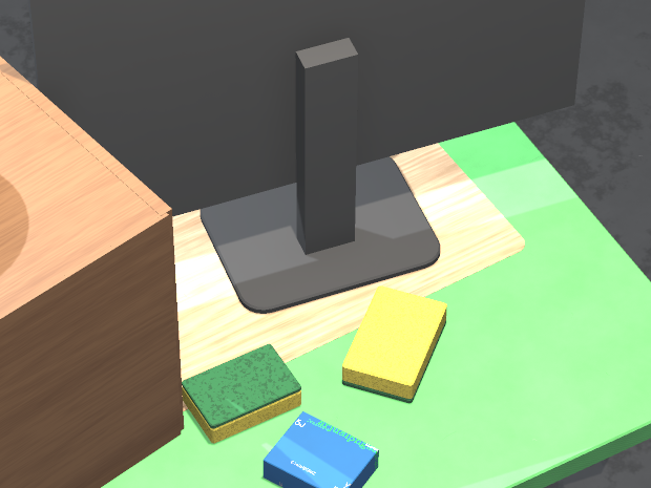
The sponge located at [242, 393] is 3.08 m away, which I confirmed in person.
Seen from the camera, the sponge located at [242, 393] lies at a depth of 3.08 m.
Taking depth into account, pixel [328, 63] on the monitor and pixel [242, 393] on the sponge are 0.38 m apart.
